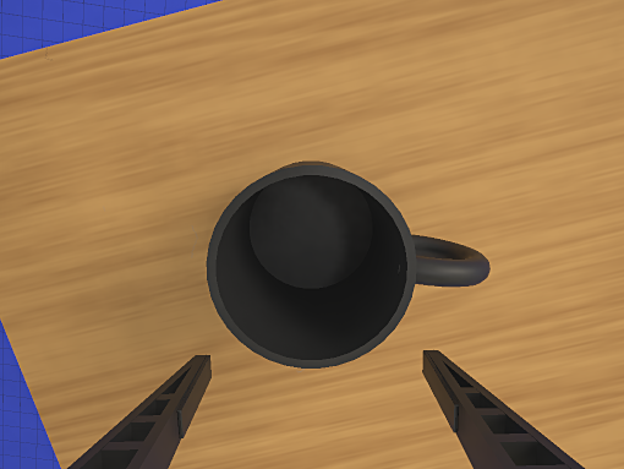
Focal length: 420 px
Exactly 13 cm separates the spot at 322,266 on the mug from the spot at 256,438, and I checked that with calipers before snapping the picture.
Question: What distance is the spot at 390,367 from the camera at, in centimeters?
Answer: 27.6 centimeters

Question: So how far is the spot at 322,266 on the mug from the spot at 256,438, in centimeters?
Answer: 13 centimeters

